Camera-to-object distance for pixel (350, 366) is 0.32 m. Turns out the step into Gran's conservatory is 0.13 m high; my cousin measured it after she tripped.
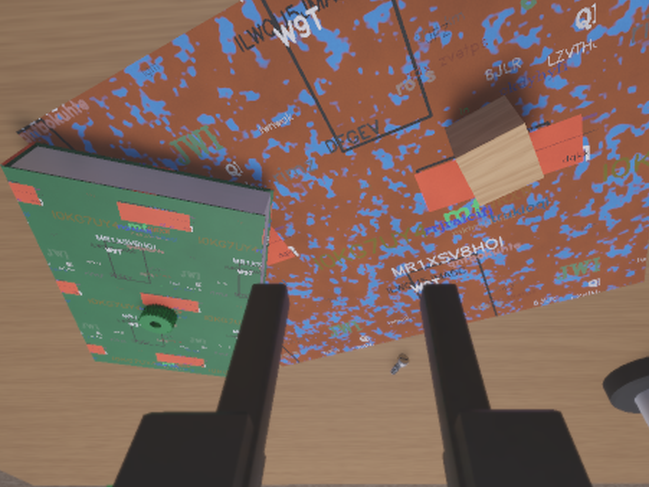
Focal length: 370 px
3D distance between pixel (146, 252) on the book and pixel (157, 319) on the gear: 0.05 m
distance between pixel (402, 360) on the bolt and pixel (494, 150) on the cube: 0.2 m
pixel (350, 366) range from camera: 0.32 m
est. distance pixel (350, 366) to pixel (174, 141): 0.23 m
